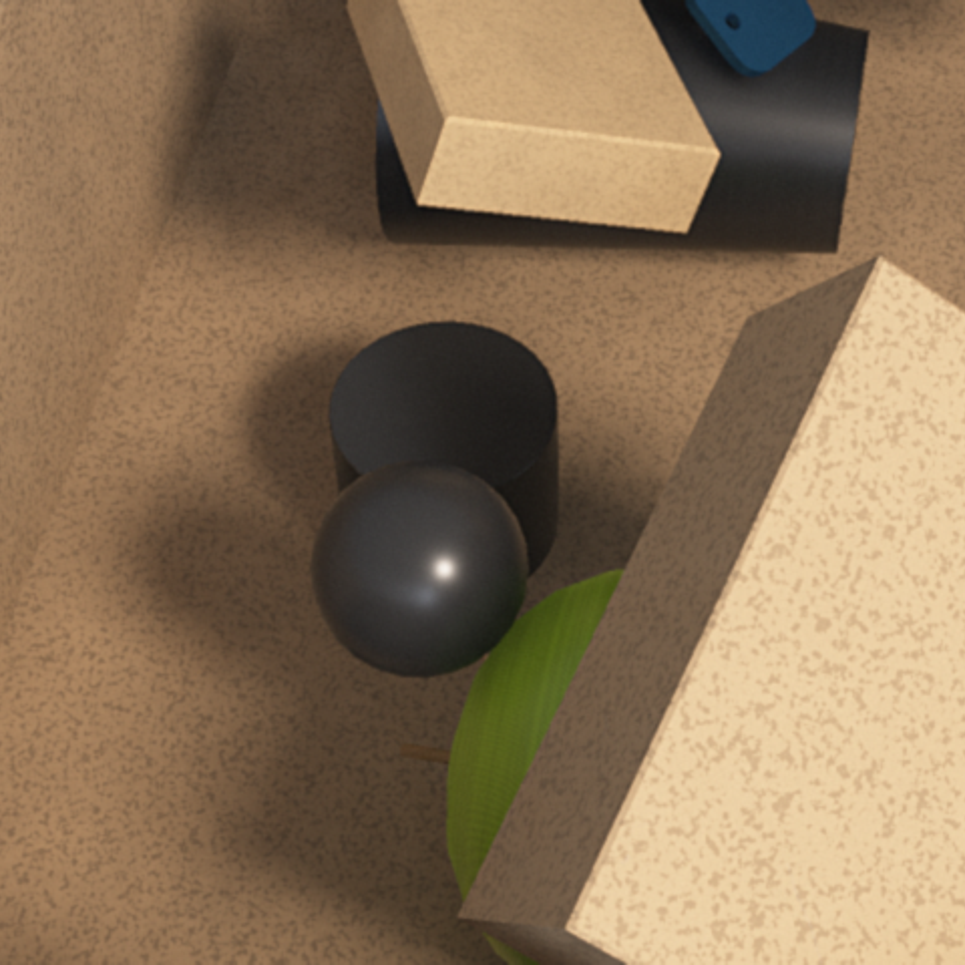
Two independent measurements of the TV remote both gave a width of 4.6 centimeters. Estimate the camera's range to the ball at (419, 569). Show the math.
Physical span ≈ 3.9 cm
Endpoints: (310, 568), (527, 568)
Apparent span = 527 − 310 = 217 px
Focal length ≈ 2260 px
Distance from the camera = focal length × physical span ÷ apparent span = 2260 × 3.9 ÷ 217 = 40.6 cm
